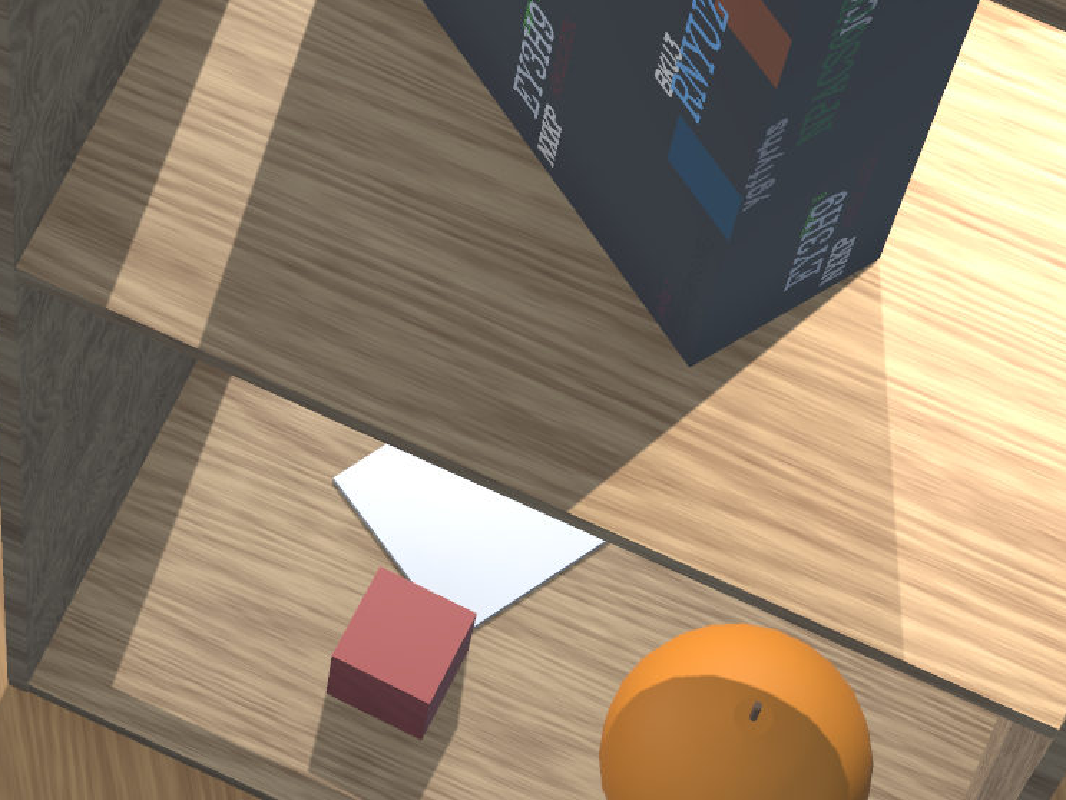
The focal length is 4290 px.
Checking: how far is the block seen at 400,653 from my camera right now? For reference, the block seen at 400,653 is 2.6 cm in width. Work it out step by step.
True size = 2.6 cm (from the question)
Endpoints: (347, 626), (452, 679)
Apparent size = sqrt((452 - 347)**2 + (679 - 626)**2) = 118 px
Depth = focal length * true size / apparent size = 4290 * 2.6 / 118 = 94.5 cm
